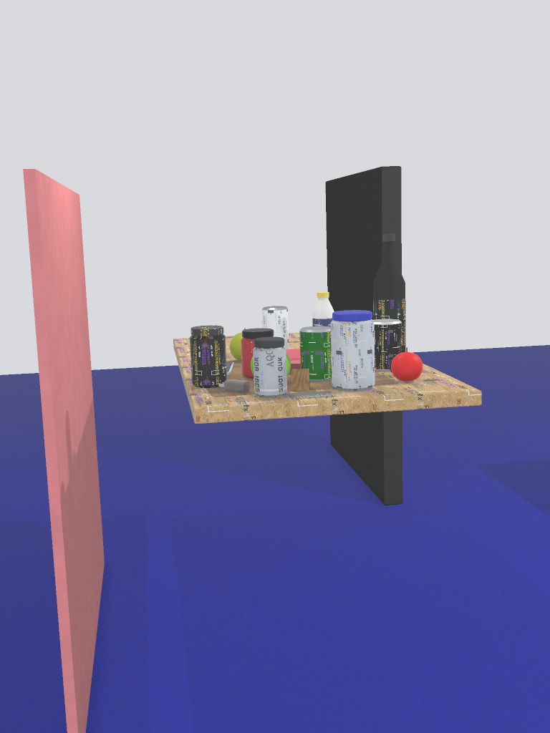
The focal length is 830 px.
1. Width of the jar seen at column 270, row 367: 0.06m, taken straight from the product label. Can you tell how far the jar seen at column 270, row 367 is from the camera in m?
1.5 m
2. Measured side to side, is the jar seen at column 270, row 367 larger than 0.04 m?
yes
